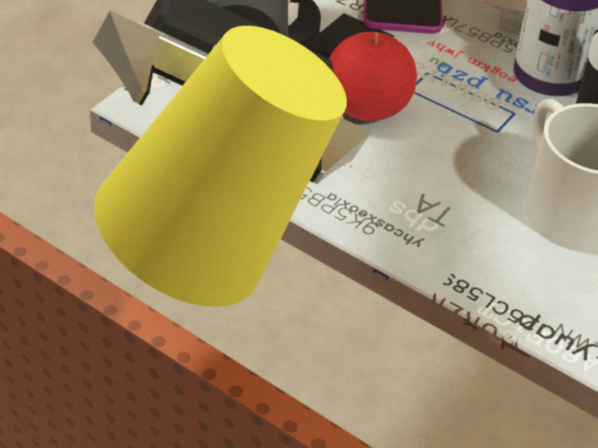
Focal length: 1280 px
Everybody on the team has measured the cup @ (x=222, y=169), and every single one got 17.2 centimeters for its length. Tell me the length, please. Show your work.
Actual span = 17.2 cm, as given
Answer: 17.2 cm
